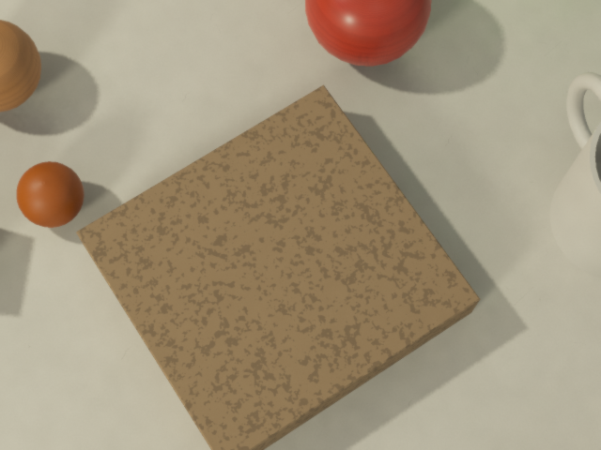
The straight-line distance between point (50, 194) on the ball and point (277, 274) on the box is 14.1 centimeters.
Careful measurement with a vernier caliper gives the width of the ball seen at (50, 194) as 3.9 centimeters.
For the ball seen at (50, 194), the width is 3.9 centimeters.
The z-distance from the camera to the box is 62.9 centimeters.
